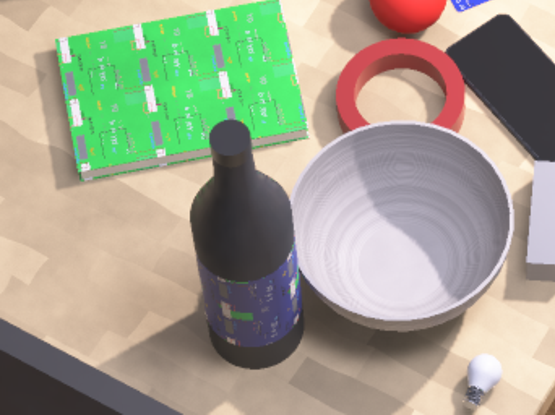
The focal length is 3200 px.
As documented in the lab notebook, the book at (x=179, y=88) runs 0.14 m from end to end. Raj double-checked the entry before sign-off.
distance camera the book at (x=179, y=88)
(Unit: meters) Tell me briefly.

1.95 m from the camera.

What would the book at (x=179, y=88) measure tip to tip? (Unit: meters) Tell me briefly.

It's 0.14 m long.

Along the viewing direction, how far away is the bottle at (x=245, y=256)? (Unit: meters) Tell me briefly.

1.75 m from the camera.

